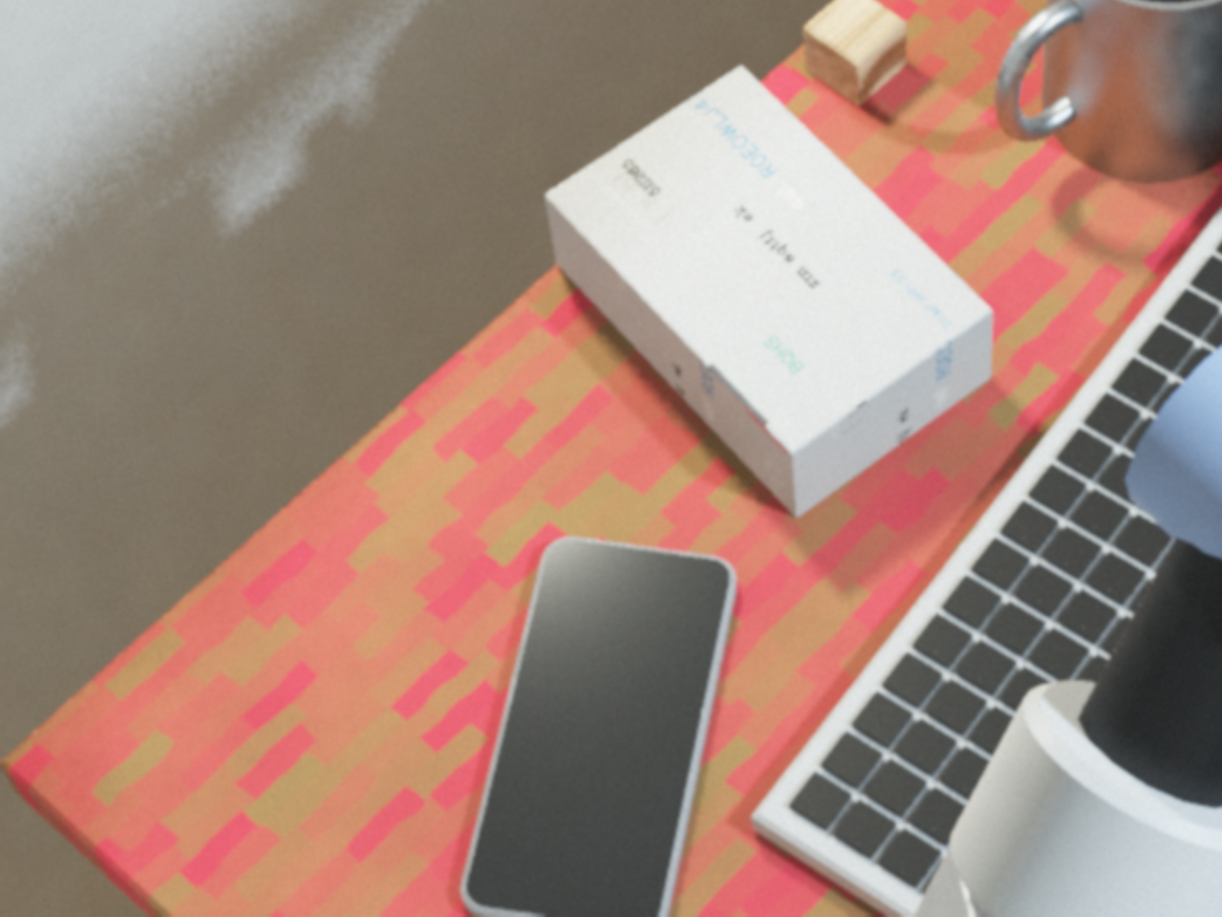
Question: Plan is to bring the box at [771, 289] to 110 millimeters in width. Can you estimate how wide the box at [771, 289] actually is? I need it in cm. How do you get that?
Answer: Depth ~ 116.6 cm
Endpoints: (668, 379), (869, 190)
Size in pixels = sqrt((869 - 668)**2 + (379 - 190)**2) = 276 px
Focal length ~ 3070 px
Actual size = depth * size in pixels / focal length = 116.6 * 276 / 3070 = 10.5 cm
